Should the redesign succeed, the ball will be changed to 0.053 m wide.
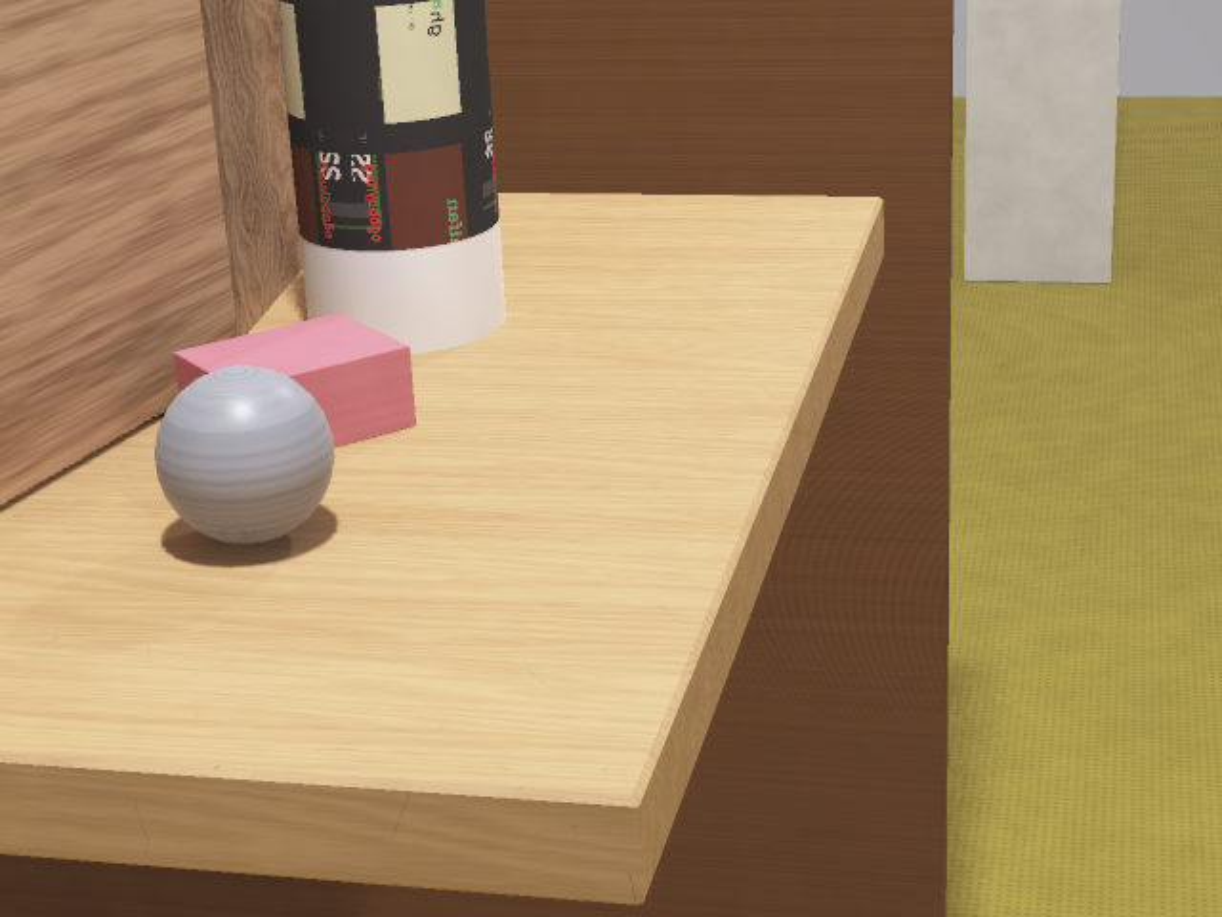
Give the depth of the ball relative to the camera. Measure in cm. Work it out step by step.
Real size ≈ 5.1 cm
Endpoints: (155, 454), (333, 454)
Size in pixels = 333 − 155 = 178 px
Focal length ≈ 2260 px
Depth = focal length × real size / size in pixels = 2260 × 5.1 / 178 = 64.8 cm
